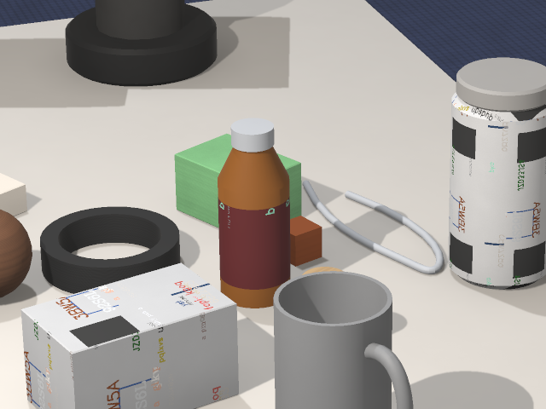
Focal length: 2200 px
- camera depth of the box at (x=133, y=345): 1.38 m
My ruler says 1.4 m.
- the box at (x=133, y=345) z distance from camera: 1.4 m
